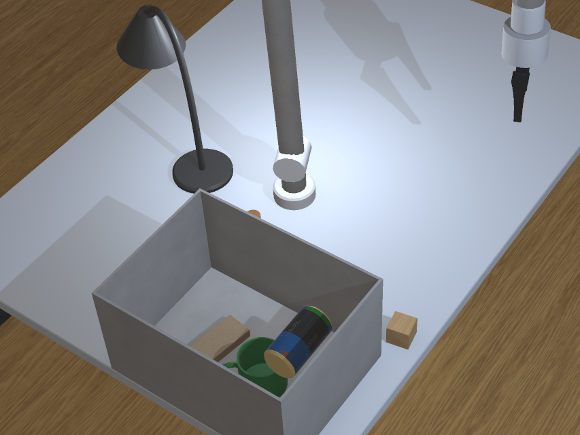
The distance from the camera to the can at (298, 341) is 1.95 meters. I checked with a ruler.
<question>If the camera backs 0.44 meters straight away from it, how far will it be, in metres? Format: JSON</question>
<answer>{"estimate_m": 2.39}</answer>
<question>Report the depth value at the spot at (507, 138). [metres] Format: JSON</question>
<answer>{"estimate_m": 2.48}</answer>
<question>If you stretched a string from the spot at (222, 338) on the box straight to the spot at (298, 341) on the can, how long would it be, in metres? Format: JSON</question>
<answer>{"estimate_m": 0.21}</answer>
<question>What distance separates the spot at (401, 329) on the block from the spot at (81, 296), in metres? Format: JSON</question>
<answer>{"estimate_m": 0.63}</answer>
